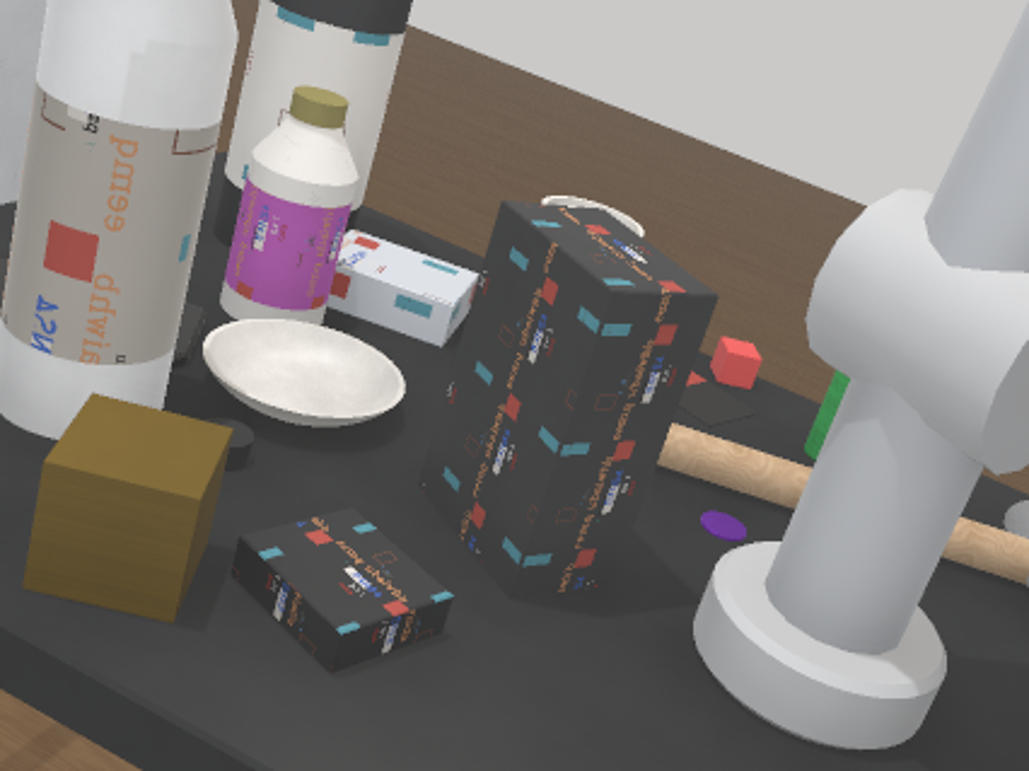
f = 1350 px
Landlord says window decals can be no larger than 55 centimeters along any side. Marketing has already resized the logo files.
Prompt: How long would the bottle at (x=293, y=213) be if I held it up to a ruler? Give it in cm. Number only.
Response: 12.8

